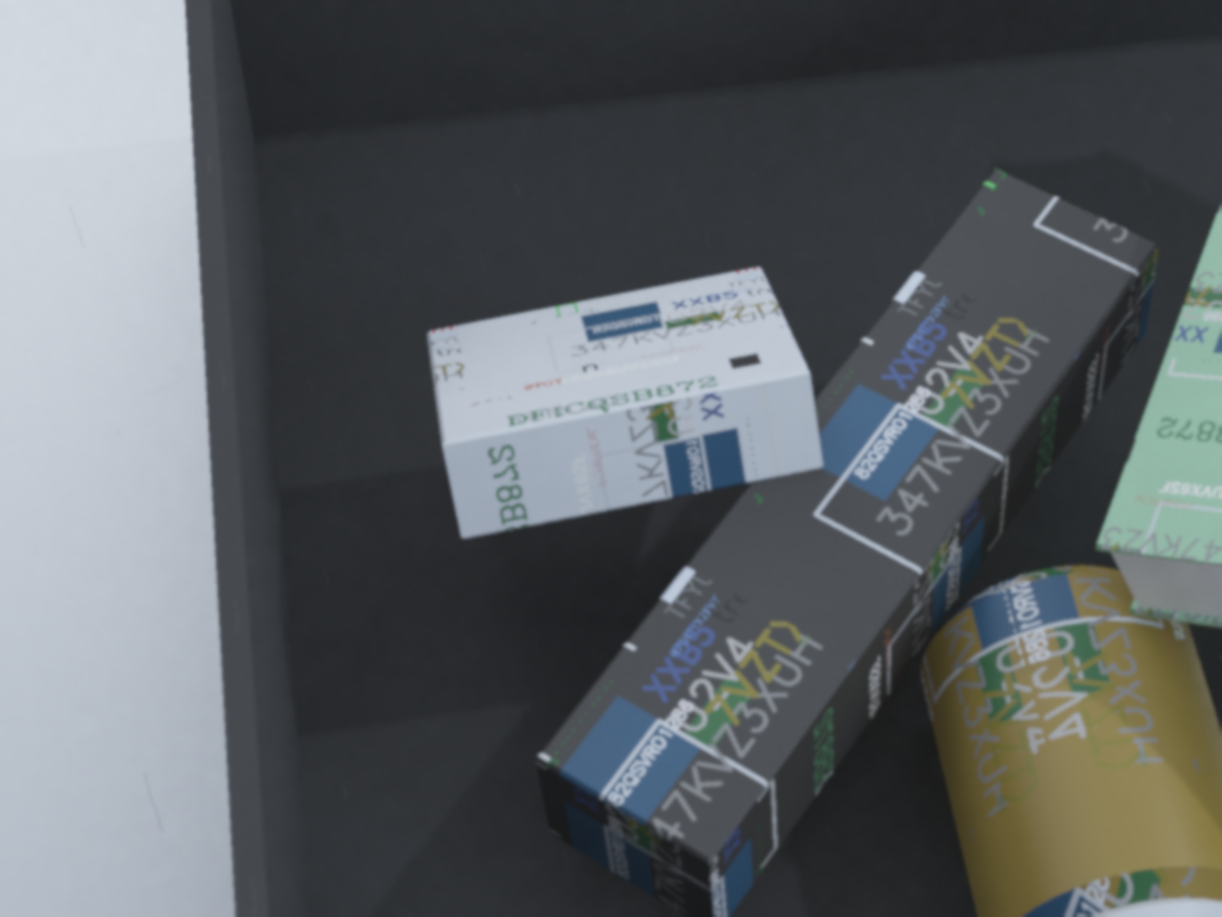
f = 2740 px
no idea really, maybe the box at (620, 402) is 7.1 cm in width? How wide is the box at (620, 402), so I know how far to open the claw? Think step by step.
Distance ≈ 62.1 cm
Opposite edges: (442, 436), (803, 364)
Span in pixels = √((803 − 442)² + (436 − 364)²) = 368 px
Real span = distance × span in pixels / focal length = 62.1 × 368 / 2740 = 8.3 cm
